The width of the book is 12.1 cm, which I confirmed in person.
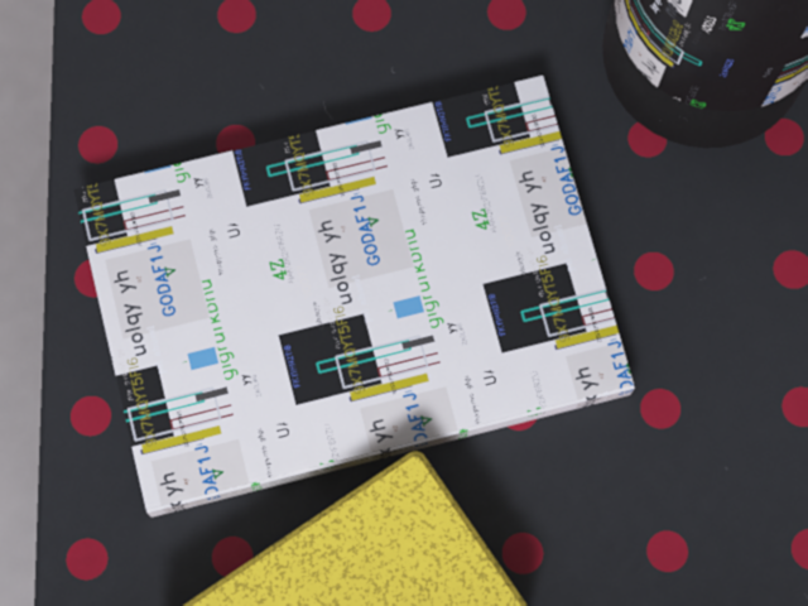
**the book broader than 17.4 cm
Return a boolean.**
false

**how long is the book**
17.4 cm

